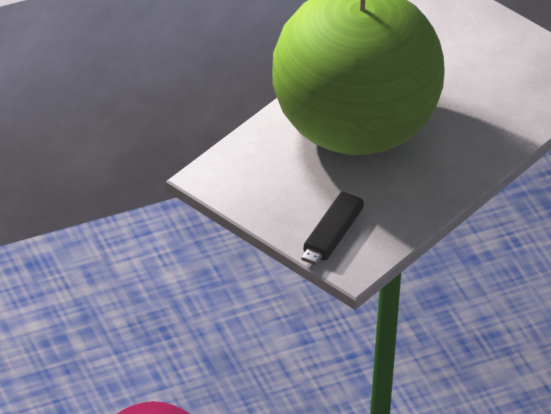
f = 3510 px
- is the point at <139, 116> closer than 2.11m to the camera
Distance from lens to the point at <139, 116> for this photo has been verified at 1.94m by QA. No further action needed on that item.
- Yes.
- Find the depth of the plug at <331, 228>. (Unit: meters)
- Around 1.46m.
